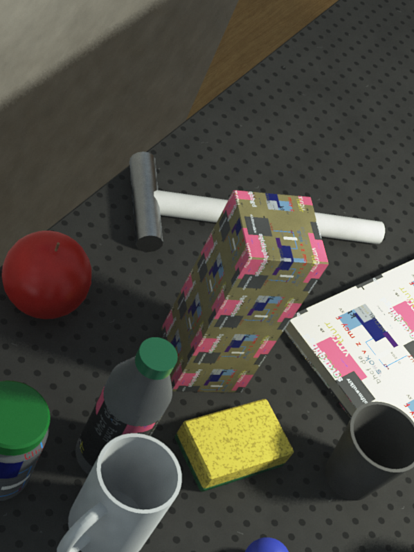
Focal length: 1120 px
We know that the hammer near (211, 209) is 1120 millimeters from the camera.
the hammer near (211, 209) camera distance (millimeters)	1120
